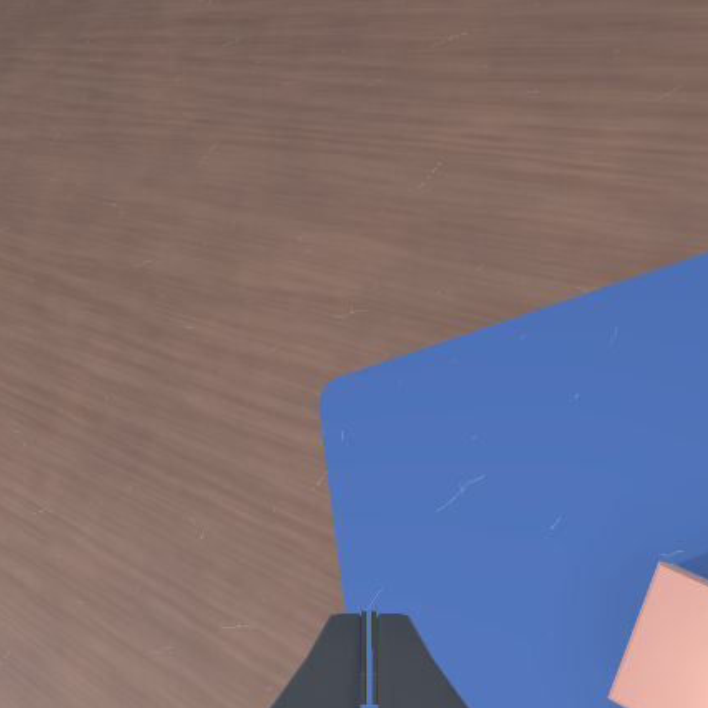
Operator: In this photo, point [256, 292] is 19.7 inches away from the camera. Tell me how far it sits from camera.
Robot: According to the information above, 19.7 inches.
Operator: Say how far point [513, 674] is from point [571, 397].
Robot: Straight line: 5.4 inches.
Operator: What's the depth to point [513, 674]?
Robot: That's 13.8 inches.
